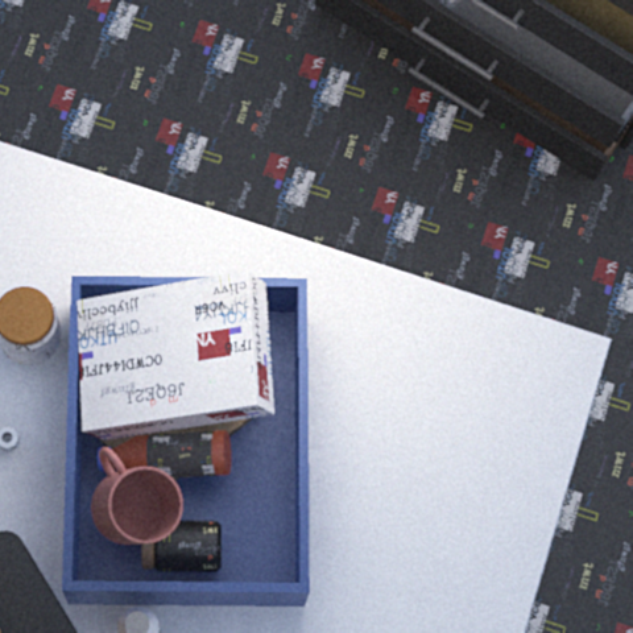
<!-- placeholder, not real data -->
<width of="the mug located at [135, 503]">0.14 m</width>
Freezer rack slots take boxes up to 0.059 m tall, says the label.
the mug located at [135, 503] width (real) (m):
0.11
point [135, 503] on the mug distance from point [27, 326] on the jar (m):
0.26
